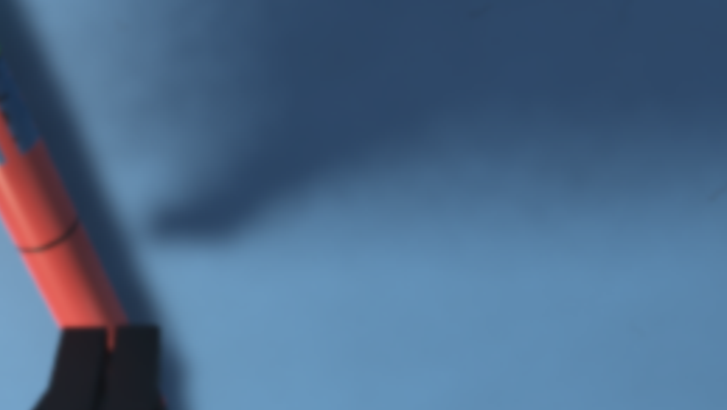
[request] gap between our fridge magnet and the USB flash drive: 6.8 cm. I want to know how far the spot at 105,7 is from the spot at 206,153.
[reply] 3.5 cm
